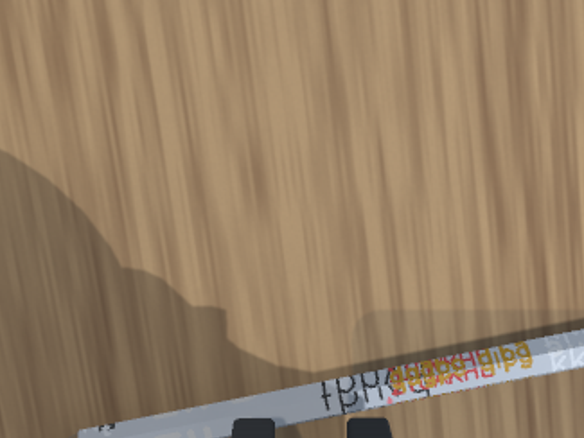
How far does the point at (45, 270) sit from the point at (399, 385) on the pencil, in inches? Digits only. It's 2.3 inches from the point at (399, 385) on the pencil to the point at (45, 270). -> 2.3
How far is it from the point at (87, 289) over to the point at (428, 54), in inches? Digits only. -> 2.5
